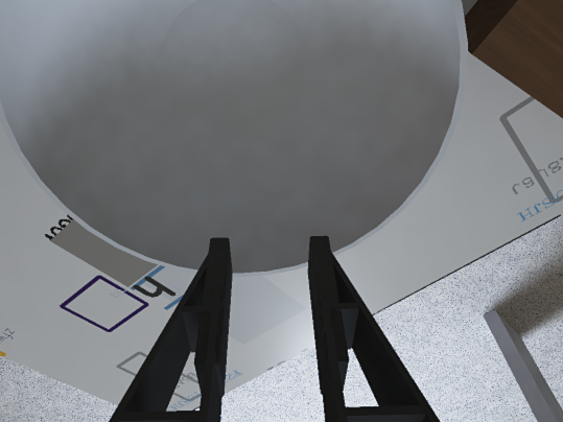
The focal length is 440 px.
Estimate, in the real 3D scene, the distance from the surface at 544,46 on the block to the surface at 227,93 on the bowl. 15.3 cm
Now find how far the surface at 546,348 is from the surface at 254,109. 193.6 cm
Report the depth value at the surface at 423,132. 21 cm
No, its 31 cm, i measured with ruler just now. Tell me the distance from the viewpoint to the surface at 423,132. 31 cm
